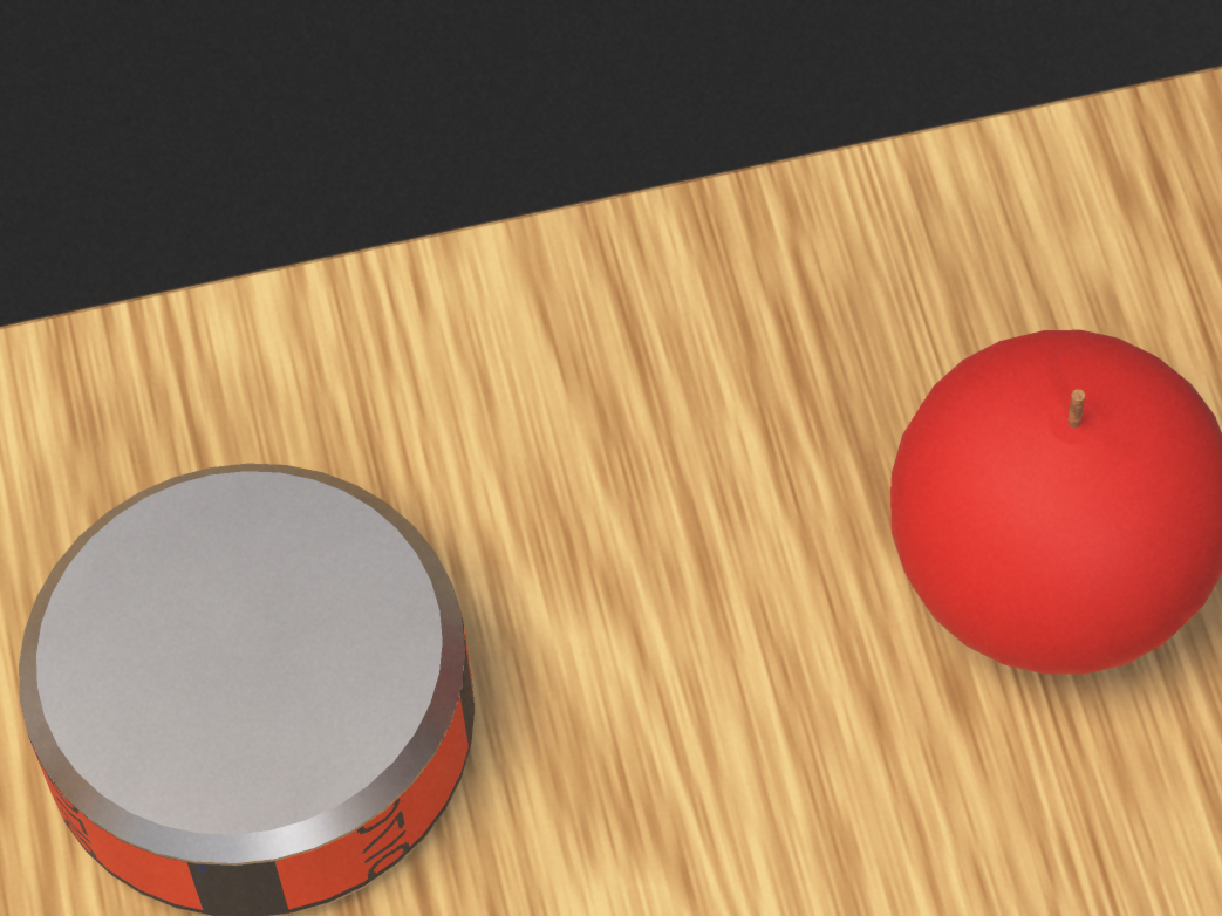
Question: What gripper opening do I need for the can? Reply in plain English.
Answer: It's about 0.084 metres across.

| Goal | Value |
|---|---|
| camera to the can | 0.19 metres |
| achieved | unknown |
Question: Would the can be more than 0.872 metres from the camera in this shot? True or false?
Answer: false

